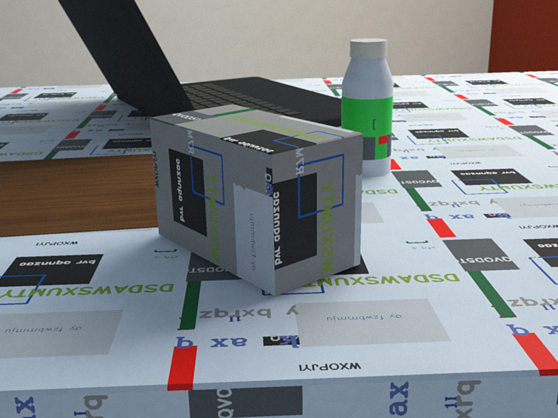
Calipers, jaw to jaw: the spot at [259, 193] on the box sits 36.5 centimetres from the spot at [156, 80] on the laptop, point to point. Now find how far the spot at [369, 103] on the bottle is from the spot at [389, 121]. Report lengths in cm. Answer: 2.6 cm
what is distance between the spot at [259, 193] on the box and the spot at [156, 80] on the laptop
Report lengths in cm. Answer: 36.5 cm
